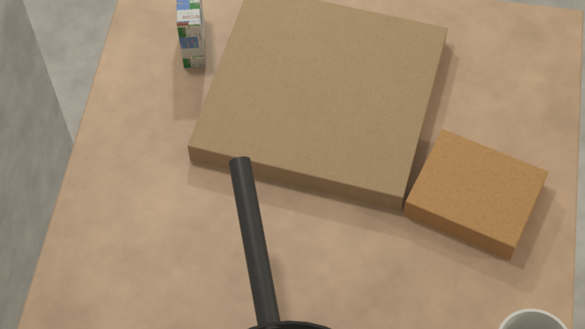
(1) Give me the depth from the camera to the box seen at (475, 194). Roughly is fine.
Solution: 46 inches.
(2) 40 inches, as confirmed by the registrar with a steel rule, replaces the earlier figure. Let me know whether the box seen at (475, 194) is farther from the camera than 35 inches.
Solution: Yep.
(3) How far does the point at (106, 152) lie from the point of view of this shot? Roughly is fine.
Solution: 42 inches.
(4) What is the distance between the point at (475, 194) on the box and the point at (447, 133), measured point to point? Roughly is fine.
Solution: 3 inches.
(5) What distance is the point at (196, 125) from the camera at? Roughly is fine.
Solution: 42 inches.
